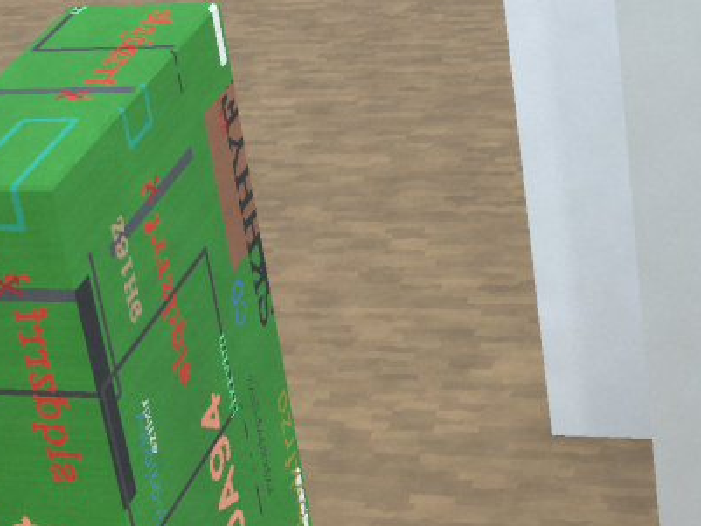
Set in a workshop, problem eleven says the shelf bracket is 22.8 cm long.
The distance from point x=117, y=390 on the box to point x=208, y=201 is 5.8 cm.
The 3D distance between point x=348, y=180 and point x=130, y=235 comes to 242.5 cm.
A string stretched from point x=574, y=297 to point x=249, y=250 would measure 166.8 cm.
